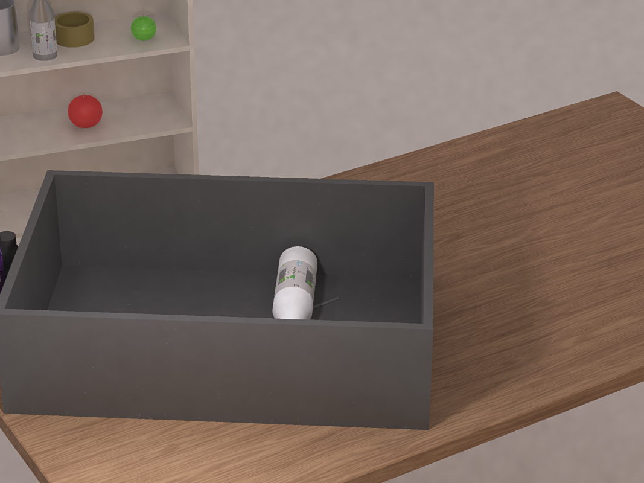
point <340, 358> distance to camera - 2.4 m
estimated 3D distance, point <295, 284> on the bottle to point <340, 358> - 0.3 m
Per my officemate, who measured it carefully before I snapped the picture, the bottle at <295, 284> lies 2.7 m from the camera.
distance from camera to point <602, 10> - 5.4 m
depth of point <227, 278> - 2.8 m
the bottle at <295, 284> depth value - 2.7 m
